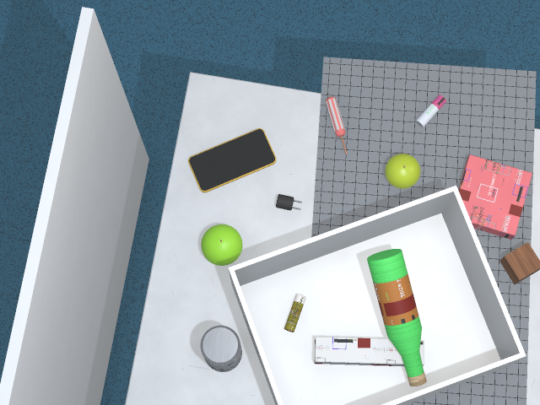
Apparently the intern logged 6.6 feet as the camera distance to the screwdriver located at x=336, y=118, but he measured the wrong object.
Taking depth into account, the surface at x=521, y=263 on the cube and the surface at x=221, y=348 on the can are 1.8 feet apart.
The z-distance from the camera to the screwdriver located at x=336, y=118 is 7.8 feet.
